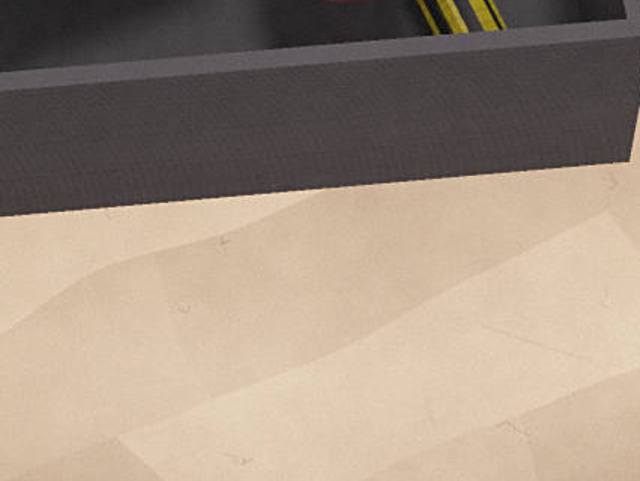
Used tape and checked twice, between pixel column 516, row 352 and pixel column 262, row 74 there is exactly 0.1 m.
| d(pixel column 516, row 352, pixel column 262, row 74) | 0.1 m. |
